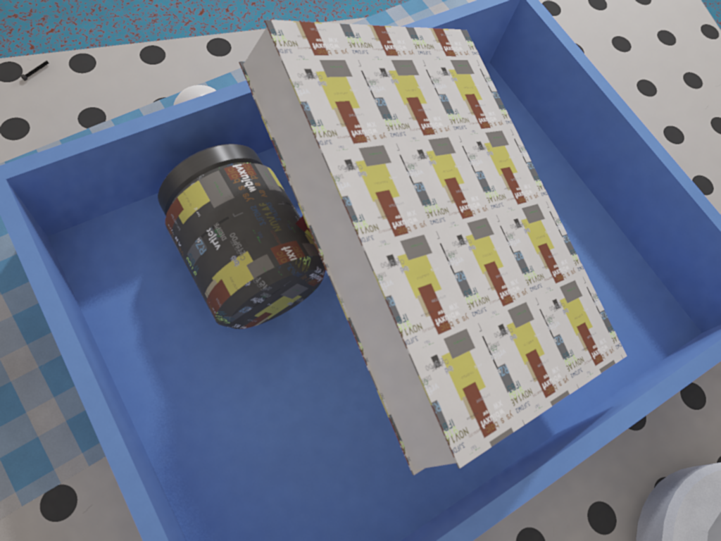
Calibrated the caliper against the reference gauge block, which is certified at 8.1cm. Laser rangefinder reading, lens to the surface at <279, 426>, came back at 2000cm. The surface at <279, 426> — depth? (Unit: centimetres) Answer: About 37.2cm, going by the photo. Is 2000cm a typo?
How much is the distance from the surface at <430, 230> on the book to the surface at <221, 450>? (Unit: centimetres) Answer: 18.6cm
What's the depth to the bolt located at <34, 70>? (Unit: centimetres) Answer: 44.6cm
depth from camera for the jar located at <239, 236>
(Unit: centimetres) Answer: 33.6cm
